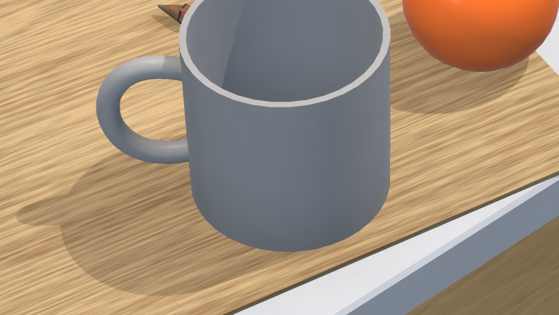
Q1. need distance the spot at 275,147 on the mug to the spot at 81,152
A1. 12.3 centimetres

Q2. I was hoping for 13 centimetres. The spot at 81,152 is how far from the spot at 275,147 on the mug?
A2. 12.3 centimetres

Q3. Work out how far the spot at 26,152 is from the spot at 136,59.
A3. 9.4 centimetres

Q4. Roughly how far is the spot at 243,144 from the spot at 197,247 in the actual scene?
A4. 6.4 centimetres

